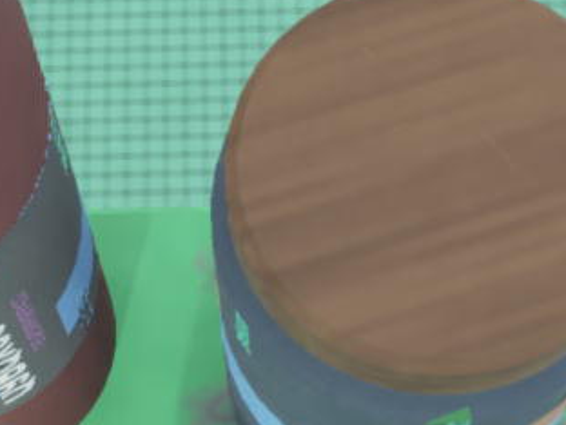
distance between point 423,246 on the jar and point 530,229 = 1.6 centimeters
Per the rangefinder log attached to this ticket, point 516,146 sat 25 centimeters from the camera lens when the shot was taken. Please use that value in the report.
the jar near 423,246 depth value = 24.4 centimeters
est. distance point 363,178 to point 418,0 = 3.2 centimeters
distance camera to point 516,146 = 25 centimeters
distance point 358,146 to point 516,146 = 2.4 centimeters
